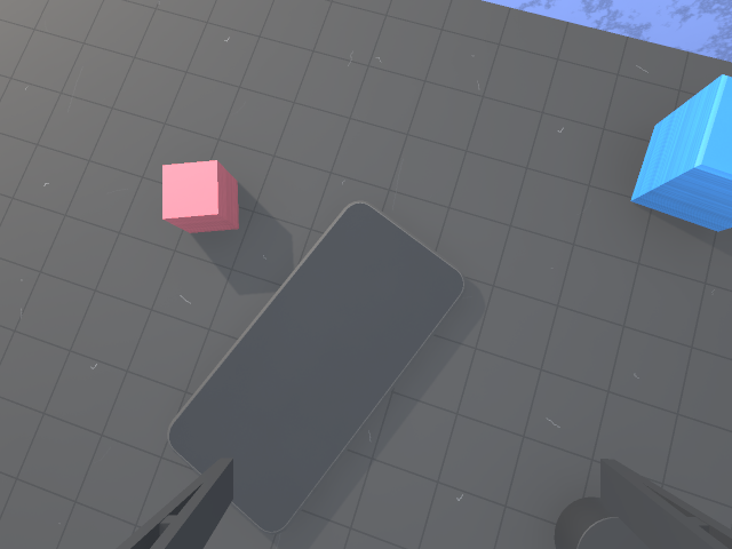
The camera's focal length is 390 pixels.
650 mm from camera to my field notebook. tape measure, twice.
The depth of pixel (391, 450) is 195 mm.
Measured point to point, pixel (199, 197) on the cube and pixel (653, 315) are 233 mm apart.
